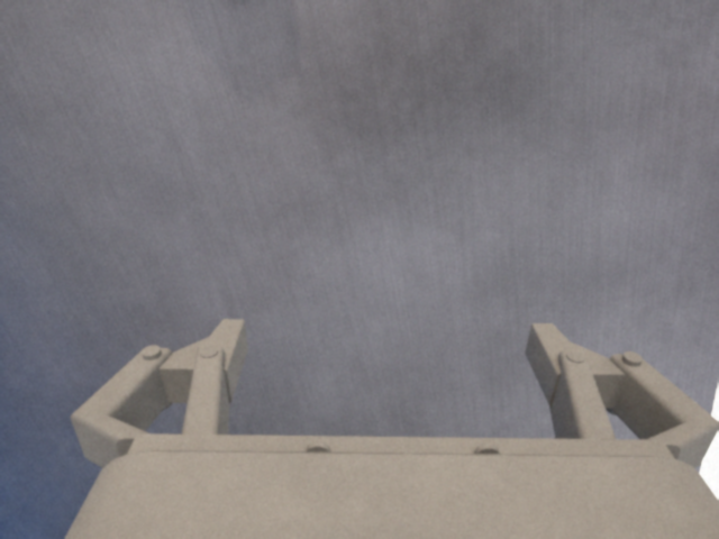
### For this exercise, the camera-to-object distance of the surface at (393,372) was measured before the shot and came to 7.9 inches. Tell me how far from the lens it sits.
7.9 inches

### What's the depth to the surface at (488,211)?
Approx. 6.6 inches

